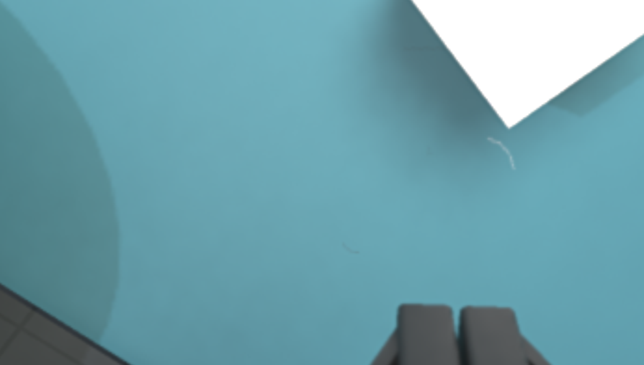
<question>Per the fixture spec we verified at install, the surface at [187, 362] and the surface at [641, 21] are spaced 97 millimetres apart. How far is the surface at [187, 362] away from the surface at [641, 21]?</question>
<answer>97 millimetres</answer>
